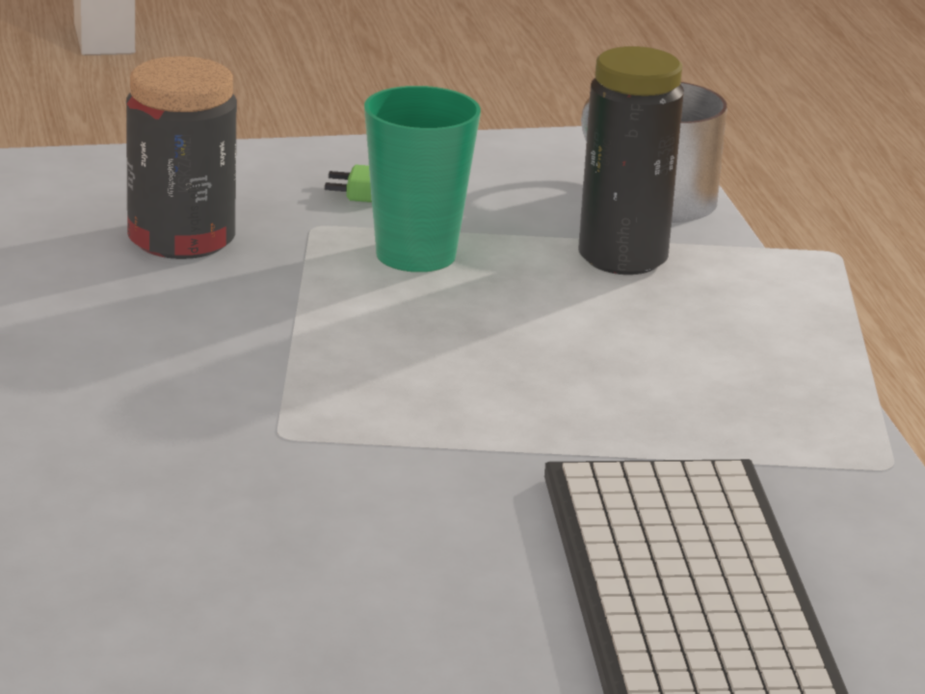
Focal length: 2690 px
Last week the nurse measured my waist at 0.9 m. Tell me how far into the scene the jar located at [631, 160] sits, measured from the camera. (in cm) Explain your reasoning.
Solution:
True span ≈ 16.2 cm
Opposite edges: (620, 274), (640, 47)
Span in the image = √((640 − 620)² + (274 − 47)²) = 228 px
Depth = focal length × true span ÷ span in the image = 2690 × 16.2 ÷ 228 = 191.1 cm
